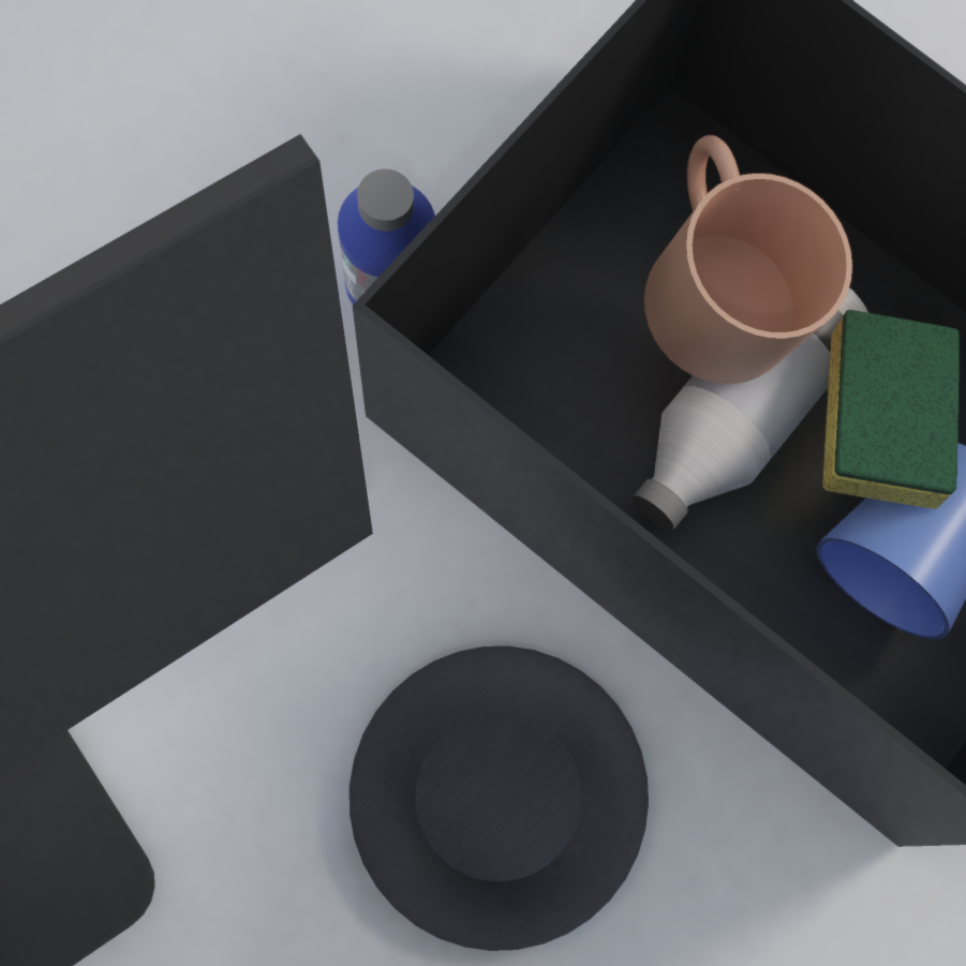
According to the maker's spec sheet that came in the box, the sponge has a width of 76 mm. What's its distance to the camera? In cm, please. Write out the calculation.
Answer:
True size = 7.6 cm (given)
Edges: (828, 405), (958, 413)
Size in pixels = sqrt((958 - 828)**2 + (413 - 405)**2) = 130 px
Focal length ~ 1380 px
Depth = focal length * true size / size in pixels = 1380 * 7.6 / 130 = 80.7 cm
